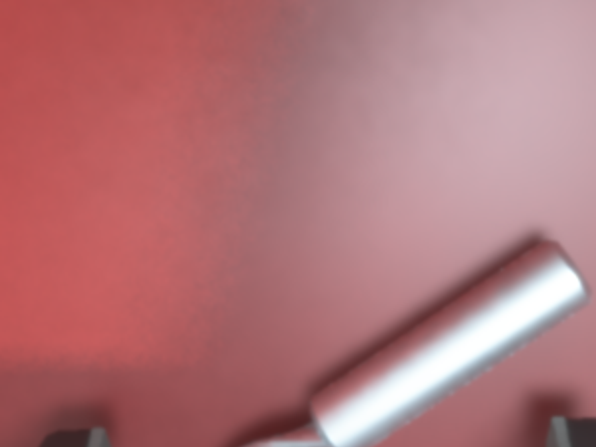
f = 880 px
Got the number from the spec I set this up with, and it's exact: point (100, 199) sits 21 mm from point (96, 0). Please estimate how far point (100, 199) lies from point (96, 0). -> 21 mm
